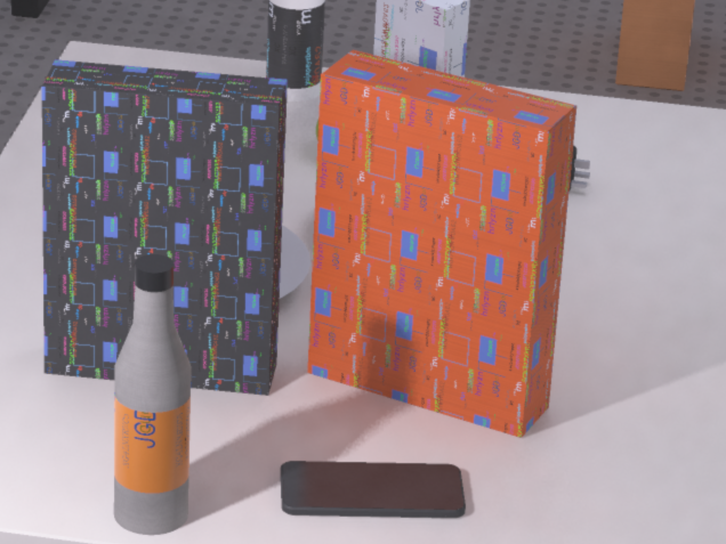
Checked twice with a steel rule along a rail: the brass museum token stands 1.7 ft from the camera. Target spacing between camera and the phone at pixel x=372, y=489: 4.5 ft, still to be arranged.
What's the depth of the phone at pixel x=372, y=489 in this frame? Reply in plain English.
Looks like 7.5 ft.
